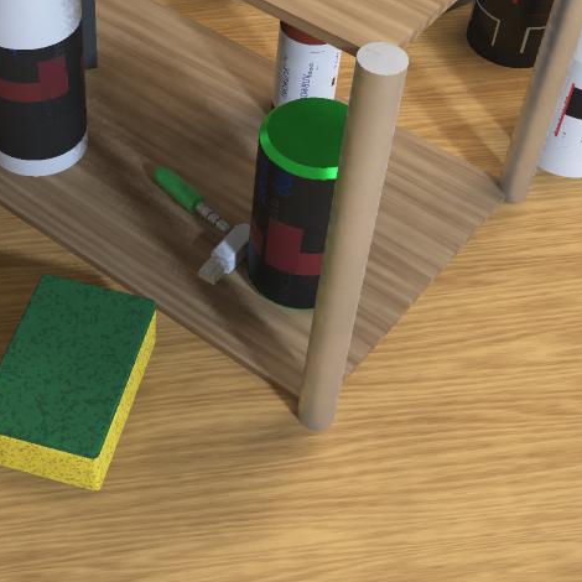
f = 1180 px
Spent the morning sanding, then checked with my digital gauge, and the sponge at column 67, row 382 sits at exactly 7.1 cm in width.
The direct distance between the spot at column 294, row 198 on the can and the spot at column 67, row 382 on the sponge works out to 14.9 cm.
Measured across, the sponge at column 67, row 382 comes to 7.1 cm.
